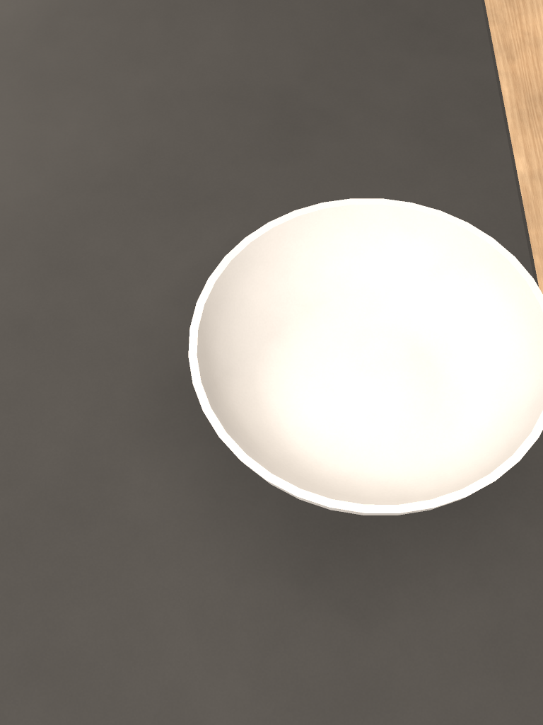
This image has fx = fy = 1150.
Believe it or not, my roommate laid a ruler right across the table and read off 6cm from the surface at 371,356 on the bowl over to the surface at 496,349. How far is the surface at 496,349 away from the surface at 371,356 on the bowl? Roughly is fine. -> 6cm
